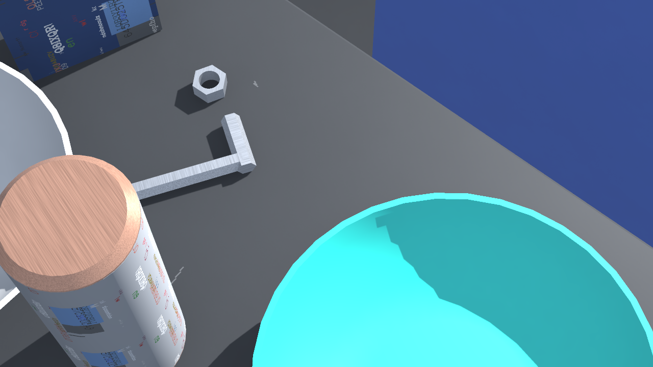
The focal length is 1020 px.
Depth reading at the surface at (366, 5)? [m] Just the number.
1.641
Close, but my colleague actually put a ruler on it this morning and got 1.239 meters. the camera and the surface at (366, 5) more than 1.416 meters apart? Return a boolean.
False
